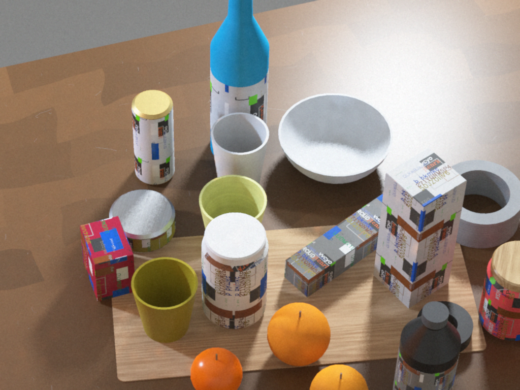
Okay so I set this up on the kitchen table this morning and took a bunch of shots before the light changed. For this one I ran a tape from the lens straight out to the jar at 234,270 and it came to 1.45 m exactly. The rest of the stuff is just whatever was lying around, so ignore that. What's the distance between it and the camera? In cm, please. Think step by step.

Depth ≈ 145.0 cm, as given
There's nothing to calculate: the depth is 145.0 cm.
